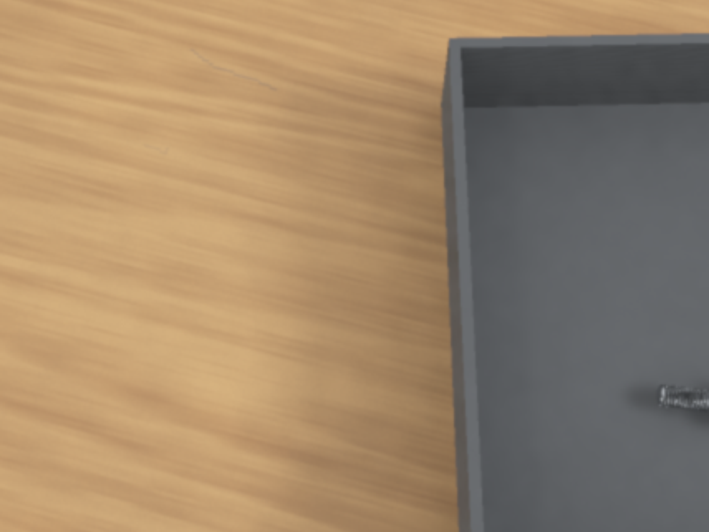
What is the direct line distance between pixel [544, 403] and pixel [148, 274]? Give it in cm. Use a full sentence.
Measured point to point, pixel [544, 403] and pixel [148, 274] are 11.8 cm apart.

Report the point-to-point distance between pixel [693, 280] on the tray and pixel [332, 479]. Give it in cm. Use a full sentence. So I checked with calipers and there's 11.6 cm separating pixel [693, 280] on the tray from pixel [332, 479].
From pixel [693, 280] on the tray to pixel [332, 479] it is 11.6 cm.

